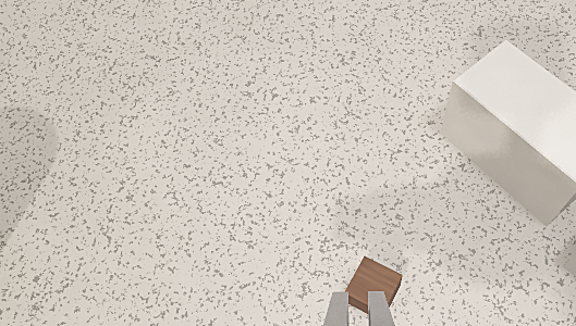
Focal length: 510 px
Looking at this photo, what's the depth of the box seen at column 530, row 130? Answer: 10.1 in
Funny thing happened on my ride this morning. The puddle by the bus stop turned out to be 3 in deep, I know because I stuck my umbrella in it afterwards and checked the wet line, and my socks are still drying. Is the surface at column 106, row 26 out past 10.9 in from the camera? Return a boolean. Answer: true
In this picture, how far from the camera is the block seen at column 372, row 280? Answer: 10.4 in
